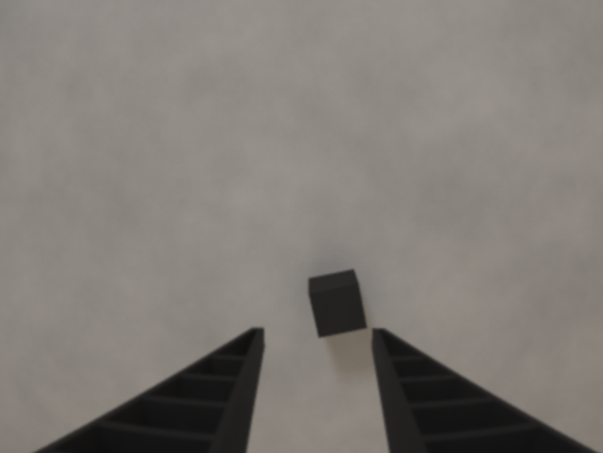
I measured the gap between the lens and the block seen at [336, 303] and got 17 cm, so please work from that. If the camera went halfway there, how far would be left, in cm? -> 8.5 cm
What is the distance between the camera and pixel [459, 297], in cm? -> 18.9 cm
